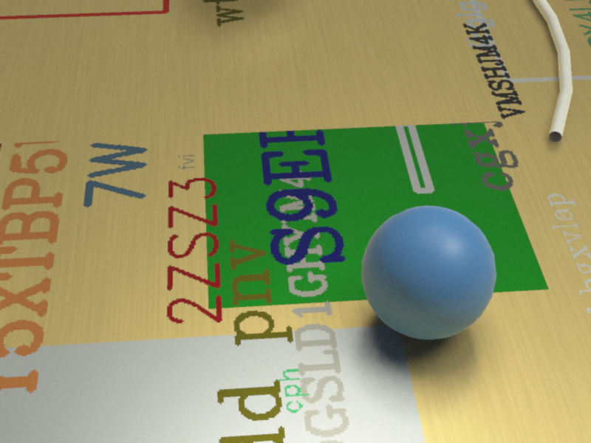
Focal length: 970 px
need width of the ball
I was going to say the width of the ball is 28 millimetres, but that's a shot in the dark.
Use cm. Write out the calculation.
Distance ≈ 30.4 cm
Endpoints: (362, 272), (496, 272)
Size in pixels = 496 − 362 = 134 px
True size = distance × size in pixels / focal length = 30.4 × 134 / 970 = 4.2 cm
